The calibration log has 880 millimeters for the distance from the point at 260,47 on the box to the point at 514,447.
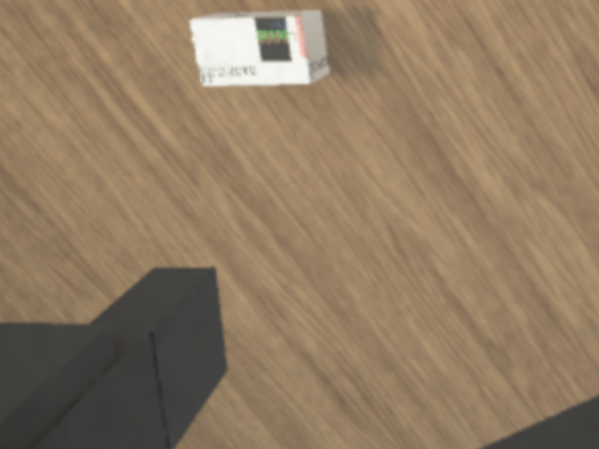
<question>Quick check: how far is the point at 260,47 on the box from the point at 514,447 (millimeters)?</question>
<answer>The stated value is 880 millimeters.</answer>
